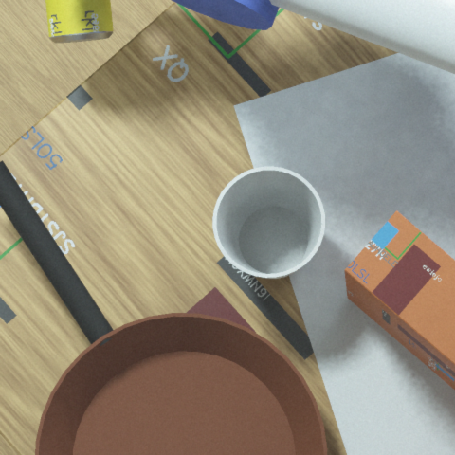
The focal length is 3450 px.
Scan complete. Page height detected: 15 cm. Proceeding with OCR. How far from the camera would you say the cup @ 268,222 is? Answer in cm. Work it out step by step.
Actual size ≈ 9.1 cm
Edge pixels: (219, 197), (319, 247)
Size in pixels = √((319 − 219)² + (247 − 197)²) = 112 px
Depth = focal length × actual size / size in pixels = 3450 × 9.1 / 112 = 280.3 cm
